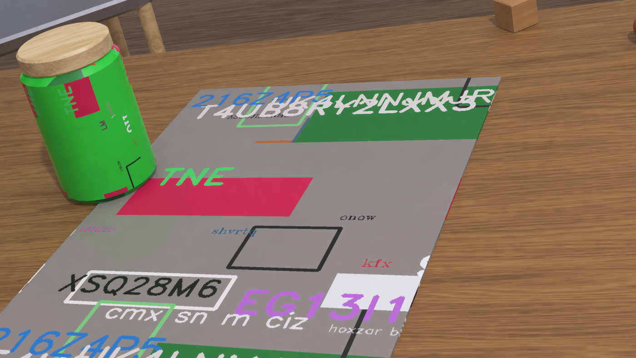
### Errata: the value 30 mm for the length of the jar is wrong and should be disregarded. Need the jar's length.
Approx. 143 mm.

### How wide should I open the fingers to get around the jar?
Approx. 77 mm.

